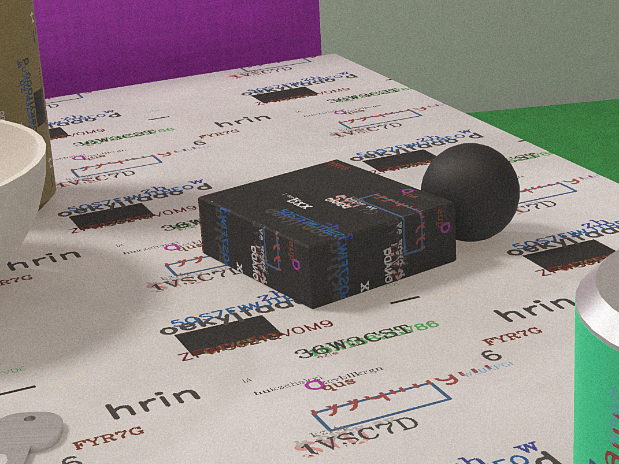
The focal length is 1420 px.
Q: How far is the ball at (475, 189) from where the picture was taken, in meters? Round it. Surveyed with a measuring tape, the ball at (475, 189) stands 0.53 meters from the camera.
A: Seen from the camera, the ball at (475, 189) lies at a depth of 0.53 meters.
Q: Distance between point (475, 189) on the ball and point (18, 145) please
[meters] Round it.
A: Point (475, 189) on the ball and point (18, 145) are 0.18 meters apart.
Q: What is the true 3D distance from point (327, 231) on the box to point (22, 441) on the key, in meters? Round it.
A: In the real scene, point (327, 231) on the box and point (22, 441) on the key are separated by 0.14 meters, point to point.
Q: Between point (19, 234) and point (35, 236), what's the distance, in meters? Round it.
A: The vector from point (19, 234) to point (35, 236) has a length of 0.08 meters.
